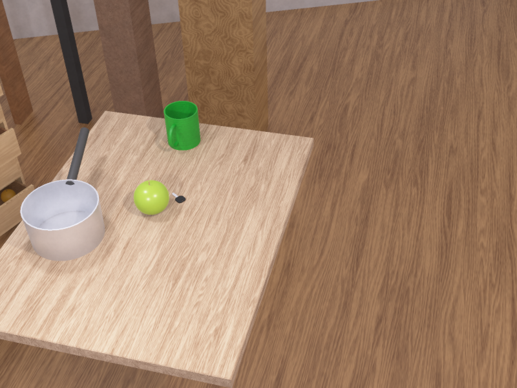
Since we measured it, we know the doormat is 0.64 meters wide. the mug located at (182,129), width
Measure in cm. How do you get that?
Depth ≈ 180.5 cm
Edge pixels: (166, 127), (199, 124)
Apparent size = √((199 − 166)² + (127 − 124)²) = 33 px
Focal length ≈ 700 px
True size = depth × apparent size ÷ focal length = 180.5 × 33 ÷ 700 = 8.5 cm
